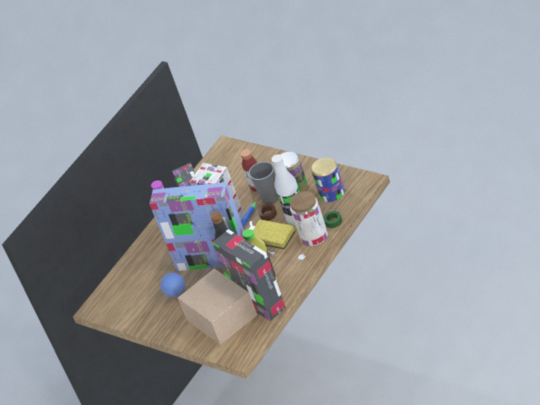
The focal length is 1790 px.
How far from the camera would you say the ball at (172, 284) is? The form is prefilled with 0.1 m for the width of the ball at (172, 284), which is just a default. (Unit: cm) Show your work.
Physical size ≈ 6.4 cm
Opposite edges: (160, 284), (184, 284)
Size in pixels = 184 − 160 = 24 px
Distance from the camera = focal length × physical size ÷ size in pixels = 1790 × 6.4 ÷ 24 = 477.3 cm
